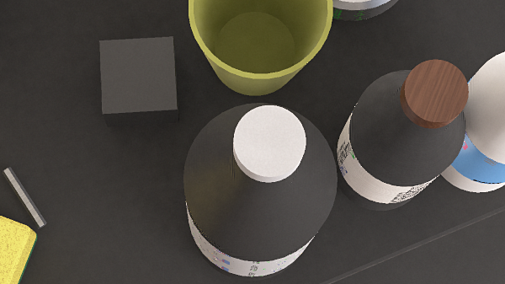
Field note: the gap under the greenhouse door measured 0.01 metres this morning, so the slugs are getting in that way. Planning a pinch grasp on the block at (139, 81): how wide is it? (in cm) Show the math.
Depth ~ 85.0 cm
Endpoints: (101, 83), (176, 79)
Size in the image = sqrt((176 - 101)**2 + (83 - 79)**2) = 75 px
Focal length ~ 1410 px
True size = depth * size in the image / focal length = 85.0 * 75 / 1410 = 4.5 cm
